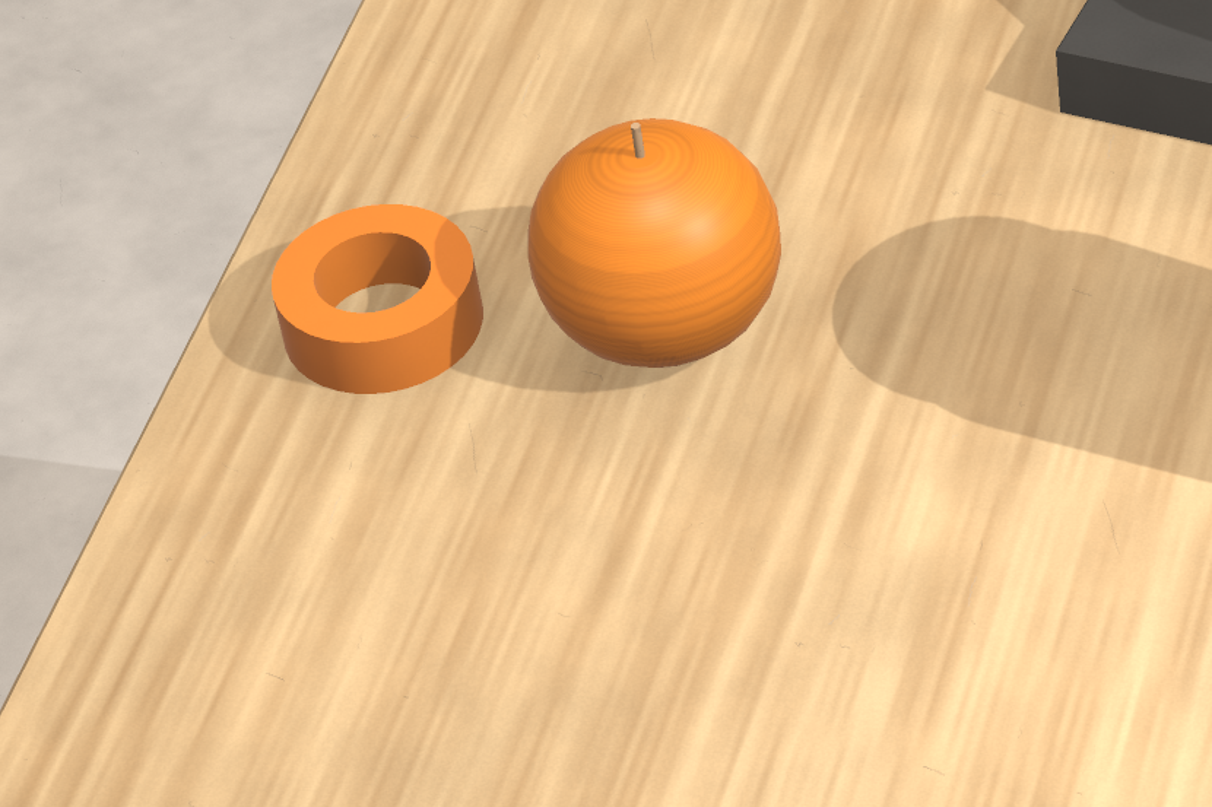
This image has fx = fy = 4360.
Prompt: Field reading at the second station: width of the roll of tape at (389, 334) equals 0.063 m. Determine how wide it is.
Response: 0.063 m

